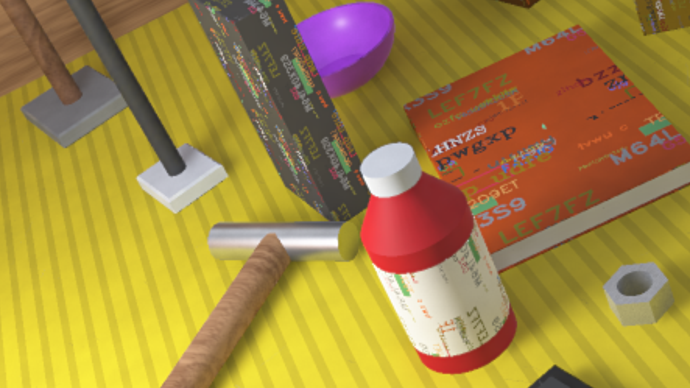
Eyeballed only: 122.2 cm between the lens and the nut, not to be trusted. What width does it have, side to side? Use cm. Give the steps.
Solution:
Distance from the camera ~ 69.0 cm
Opposite edges: (609, 304), (668, 284)
Apparent size = sqrt((668 - 609)**2 + (304 - 284)**2) = 62 px
Focal length ~ 1250 px
Physical size = distance from the camera * apparent size / focal length = 69.0 * 62 / 1250 = 3.4 cm
